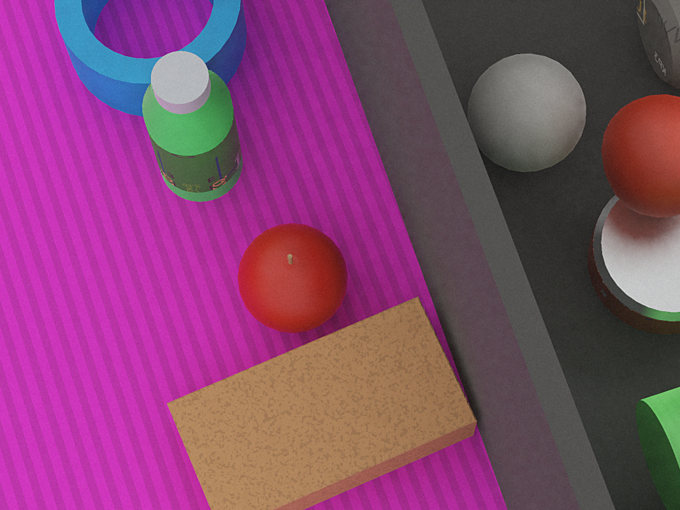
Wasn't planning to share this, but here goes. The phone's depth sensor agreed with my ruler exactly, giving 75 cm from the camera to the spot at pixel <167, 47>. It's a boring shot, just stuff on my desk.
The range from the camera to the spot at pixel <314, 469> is 66.3 cm.
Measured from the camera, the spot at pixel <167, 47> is 75 cm away.
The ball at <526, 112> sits 68.5 cm from the camera.
